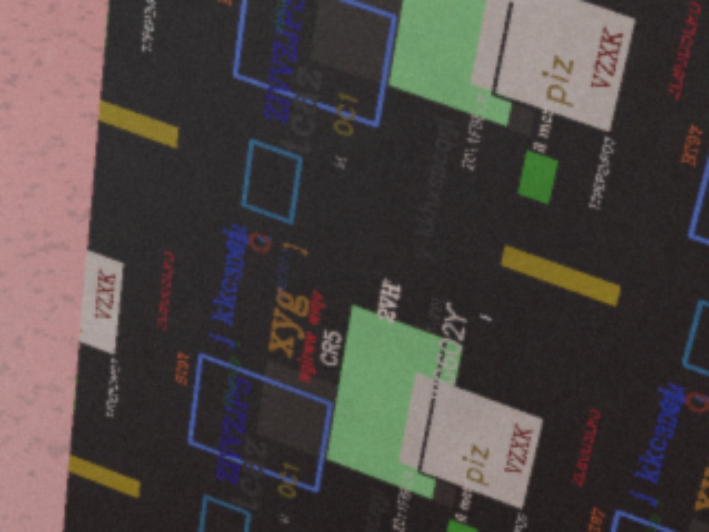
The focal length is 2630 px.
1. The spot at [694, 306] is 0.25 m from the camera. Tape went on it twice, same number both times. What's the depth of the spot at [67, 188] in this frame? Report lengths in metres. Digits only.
0.415
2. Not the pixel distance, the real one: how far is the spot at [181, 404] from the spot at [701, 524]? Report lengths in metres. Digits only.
0.058
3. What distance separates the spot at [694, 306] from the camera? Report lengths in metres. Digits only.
0.25
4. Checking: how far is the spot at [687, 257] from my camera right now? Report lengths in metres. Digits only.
0.247
